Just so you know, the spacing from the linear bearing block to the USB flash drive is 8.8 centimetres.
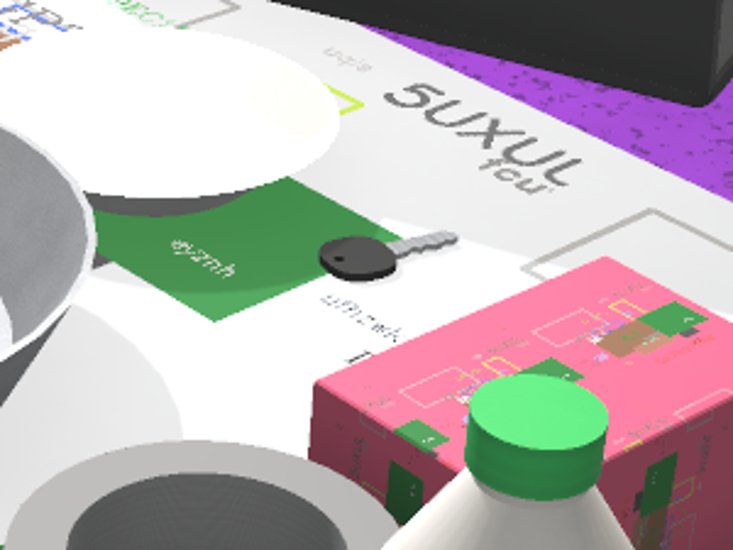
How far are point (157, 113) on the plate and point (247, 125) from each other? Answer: 3.7 centimetres
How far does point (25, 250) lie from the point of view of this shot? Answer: 88.2 centimetres
